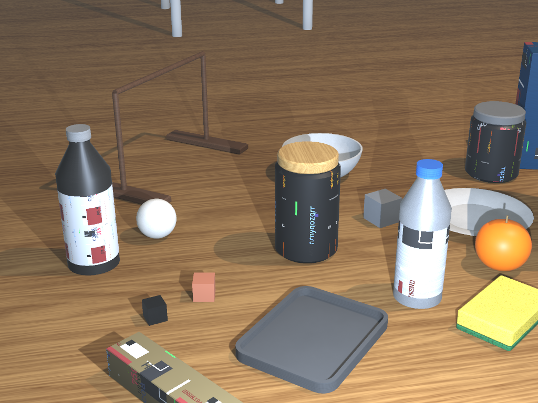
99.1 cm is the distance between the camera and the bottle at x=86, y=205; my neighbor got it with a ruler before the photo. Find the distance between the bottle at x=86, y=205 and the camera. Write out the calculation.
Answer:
Distance from the camera ≈ 99.1 cm (as stated)
Answer: 99.1 cm
